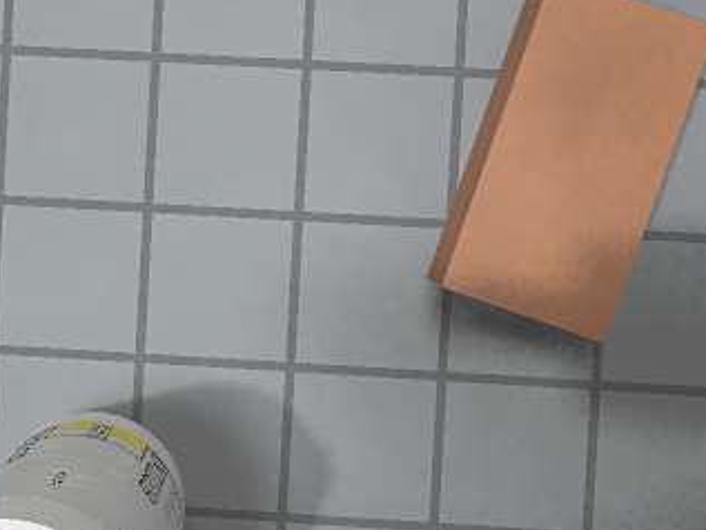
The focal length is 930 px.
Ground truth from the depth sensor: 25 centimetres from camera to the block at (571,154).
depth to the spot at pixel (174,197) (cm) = 26.5
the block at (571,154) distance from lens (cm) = 25
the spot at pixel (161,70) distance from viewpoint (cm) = 26.2
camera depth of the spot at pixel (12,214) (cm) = 26.1
